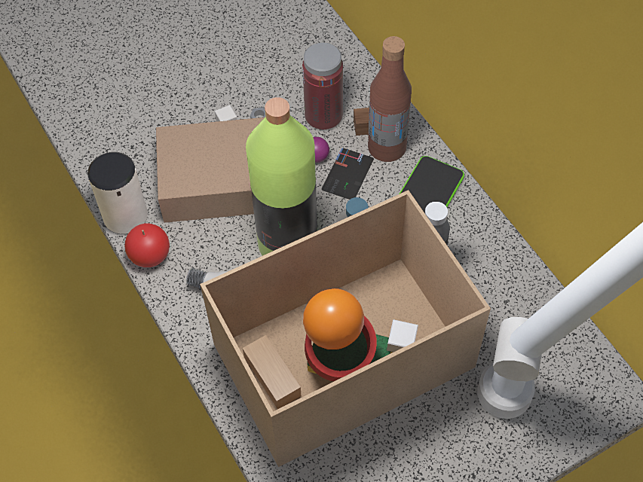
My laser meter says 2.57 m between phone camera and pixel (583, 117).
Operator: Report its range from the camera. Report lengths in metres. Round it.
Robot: 2.57 m
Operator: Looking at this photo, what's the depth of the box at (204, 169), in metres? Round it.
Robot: 1.53 m
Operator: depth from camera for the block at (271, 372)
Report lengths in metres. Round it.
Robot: 1.39 m
